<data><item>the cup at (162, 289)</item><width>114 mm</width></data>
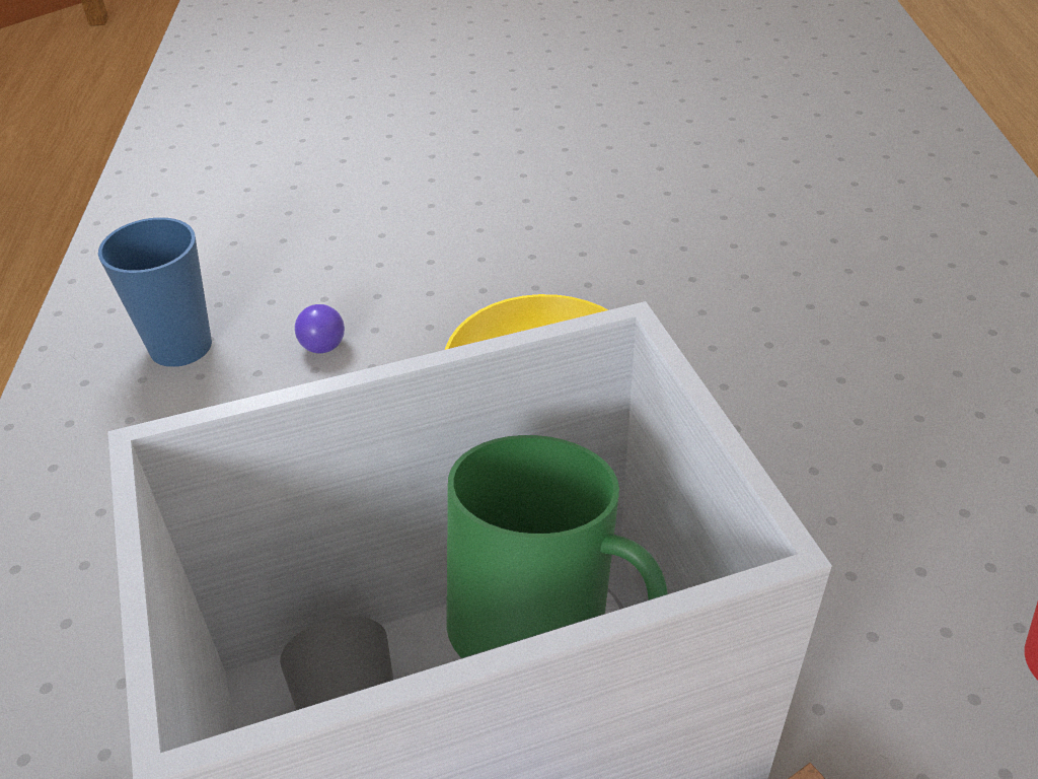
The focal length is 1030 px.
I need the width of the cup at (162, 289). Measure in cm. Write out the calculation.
Actual size = 11.4 cm (as stated)
So the width is 11.4 cm.
